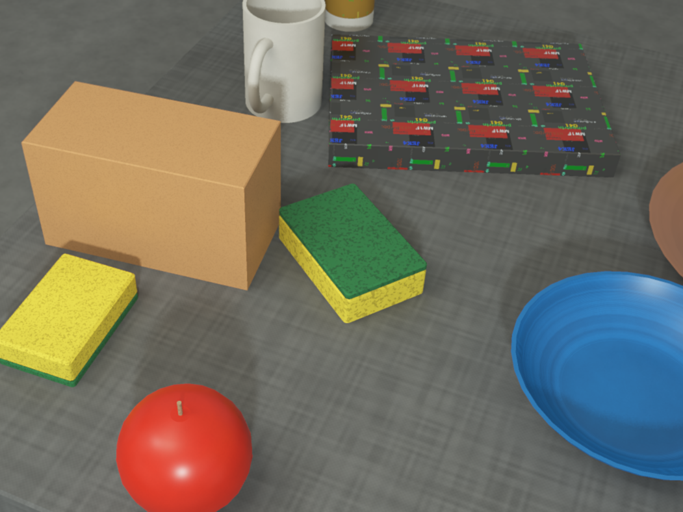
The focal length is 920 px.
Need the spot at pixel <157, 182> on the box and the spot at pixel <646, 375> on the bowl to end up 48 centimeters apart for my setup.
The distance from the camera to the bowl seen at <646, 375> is 64.2 centimeters.
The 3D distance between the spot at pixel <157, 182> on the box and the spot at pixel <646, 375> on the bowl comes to 36.4 centimeters.
